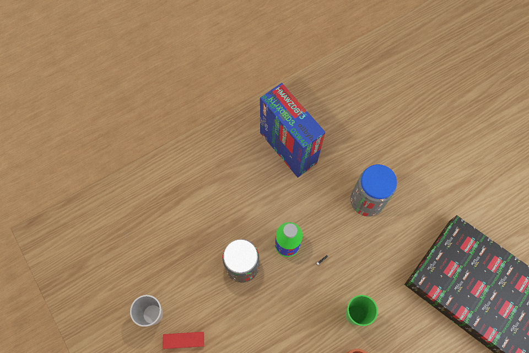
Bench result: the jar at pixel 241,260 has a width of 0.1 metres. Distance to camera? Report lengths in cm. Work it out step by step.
Actual size ≈ 10.0 cm (given)
Edges: (222, 261), (259, 261)
Size in pixels = 259 − 222 = 37 px
Focal length ≈ 540 px
Distance from the camera = focal length × actual size / size in pixels = 540 × 10.0 / 37 = 145.9 cm
